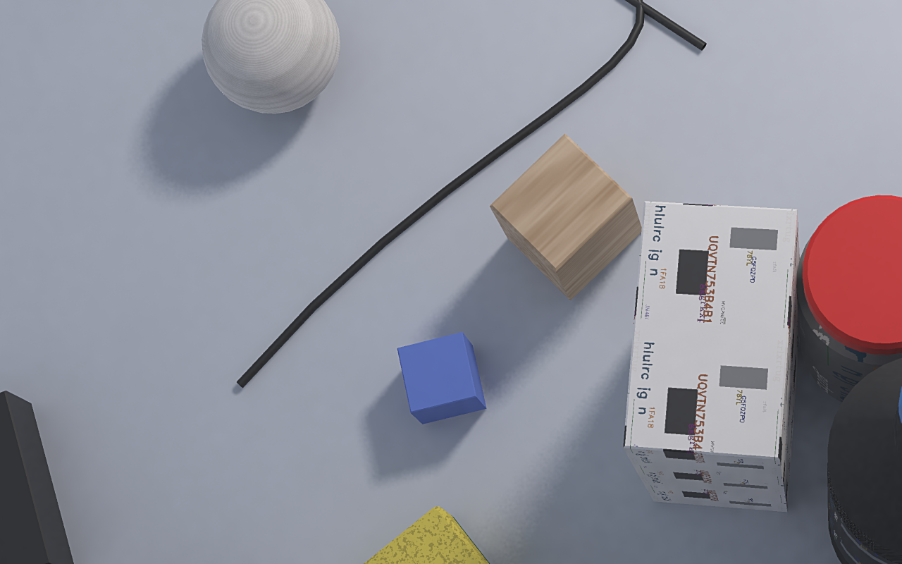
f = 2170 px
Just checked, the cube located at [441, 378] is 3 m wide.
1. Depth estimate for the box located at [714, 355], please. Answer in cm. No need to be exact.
85cm.
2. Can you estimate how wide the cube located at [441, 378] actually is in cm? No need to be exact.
I think there's been a mix-up: it looks like 3cm, not 3 m.
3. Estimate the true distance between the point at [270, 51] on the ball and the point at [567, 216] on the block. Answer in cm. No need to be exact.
16cm.
